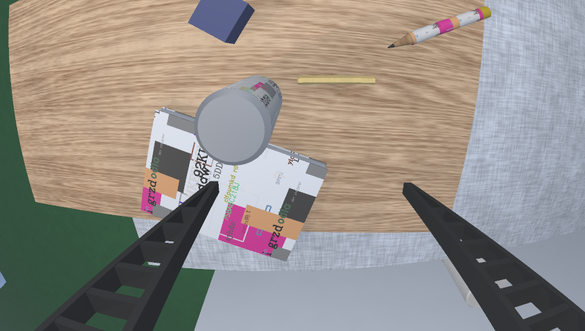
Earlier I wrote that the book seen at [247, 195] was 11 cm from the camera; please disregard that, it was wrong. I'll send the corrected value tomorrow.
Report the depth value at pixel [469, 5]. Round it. Approximately 26 cm.
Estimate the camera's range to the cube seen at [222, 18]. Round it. That's 24 cm.
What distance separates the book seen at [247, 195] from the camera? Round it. Maybe 33 cm.
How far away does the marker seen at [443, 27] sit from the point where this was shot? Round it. It's roughly 26 cm from the lens.
